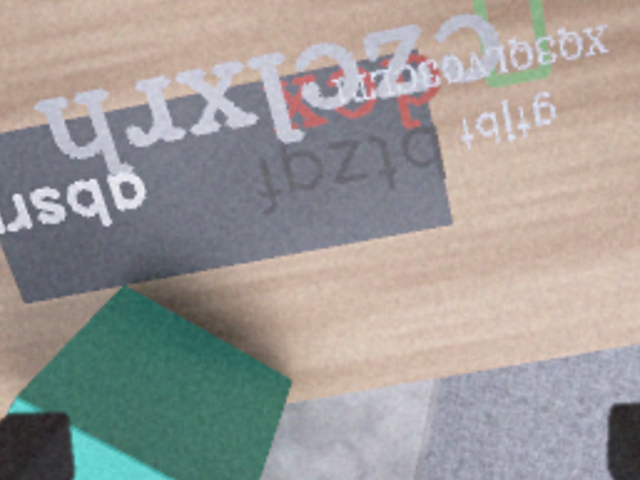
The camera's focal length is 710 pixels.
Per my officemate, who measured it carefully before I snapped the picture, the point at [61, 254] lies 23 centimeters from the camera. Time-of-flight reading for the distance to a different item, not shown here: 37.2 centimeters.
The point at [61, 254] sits 23 centimeters from the camera.
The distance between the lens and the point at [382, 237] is 21.3 centimeters.
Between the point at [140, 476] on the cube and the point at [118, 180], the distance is 8.4 centimeters.
